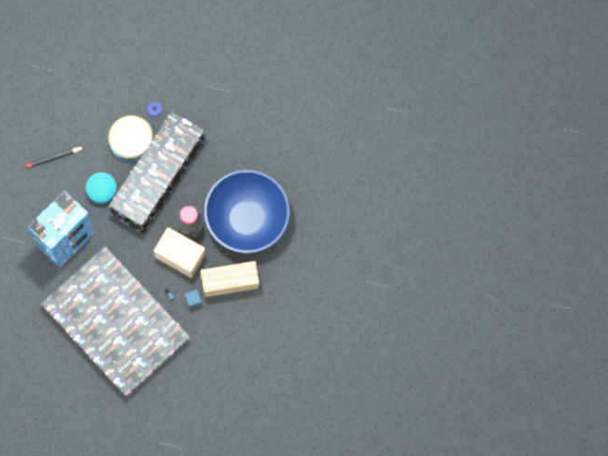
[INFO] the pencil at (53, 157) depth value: 286 cm
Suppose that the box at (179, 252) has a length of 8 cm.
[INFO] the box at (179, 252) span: 8 cm
